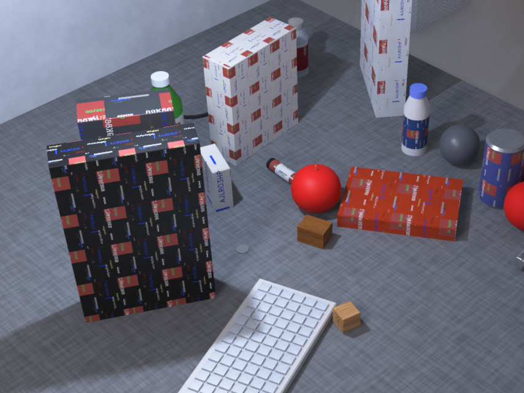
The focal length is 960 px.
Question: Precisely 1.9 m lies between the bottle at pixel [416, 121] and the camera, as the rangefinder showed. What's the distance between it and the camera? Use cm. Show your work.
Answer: Distance from the camera = 190.0 cm (from the question)
No estimate is needed, so the answer is 190.0 cm.
